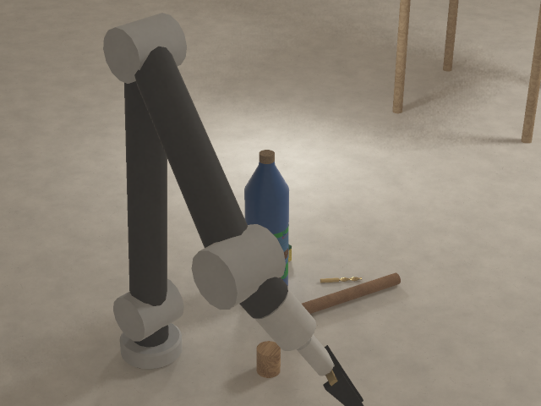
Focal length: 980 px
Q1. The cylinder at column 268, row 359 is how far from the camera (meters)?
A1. About 1.75 m.

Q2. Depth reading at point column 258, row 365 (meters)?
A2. About 1.77 m.

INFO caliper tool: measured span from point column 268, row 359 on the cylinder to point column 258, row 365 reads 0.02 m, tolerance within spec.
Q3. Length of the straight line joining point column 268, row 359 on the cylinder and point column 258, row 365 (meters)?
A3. 0.02 m.

